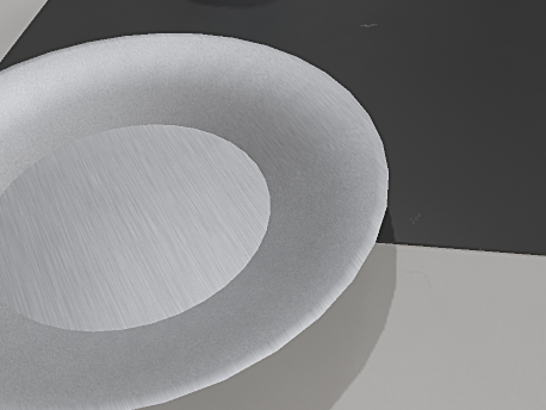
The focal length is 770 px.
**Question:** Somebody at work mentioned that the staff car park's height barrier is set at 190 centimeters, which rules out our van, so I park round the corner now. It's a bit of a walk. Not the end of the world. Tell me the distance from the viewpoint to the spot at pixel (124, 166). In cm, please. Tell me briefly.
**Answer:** I'd say 23.4cm.

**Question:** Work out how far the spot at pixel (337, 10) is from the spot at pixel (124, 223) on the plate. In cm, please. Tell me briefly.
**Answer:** ~13.4cm

